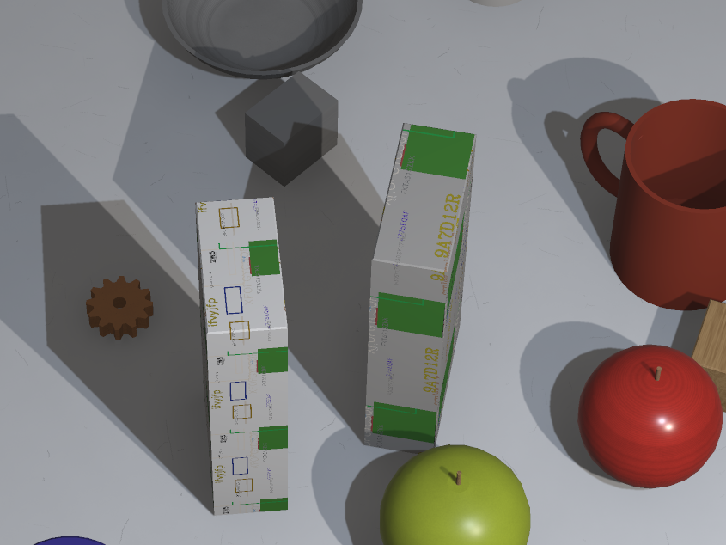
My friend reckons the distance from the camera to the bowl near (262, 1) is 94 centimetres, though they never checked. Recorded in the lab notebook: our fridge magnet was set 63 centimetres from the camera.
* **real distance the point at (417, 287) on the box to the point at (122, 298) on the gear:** 24 centimetres
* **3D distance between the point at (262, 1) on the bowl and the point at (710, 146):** 31 centimetres
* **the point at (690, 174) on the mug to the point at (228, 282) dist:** 36 centimetres
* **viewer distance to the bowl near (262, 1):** 172 centimetres
